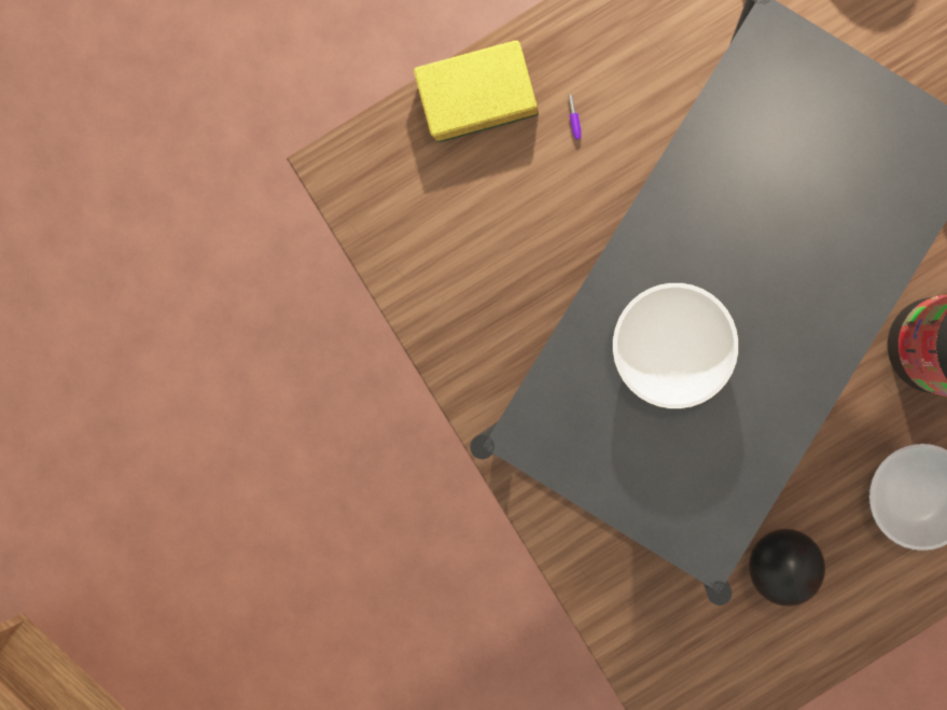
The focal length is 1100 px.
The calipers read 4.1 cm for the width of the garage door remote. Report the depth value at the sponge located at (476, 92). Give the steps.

Physical size ≈ 6.9 cm
Edges: (466, 54), (486, 129)
Size in pixels = √((486 - 466)² + (129 - 54)²) = 78 px
Depth = focal length · physical size / size in pixels = 1100 · 6.9 / 78 = 97.3 cm
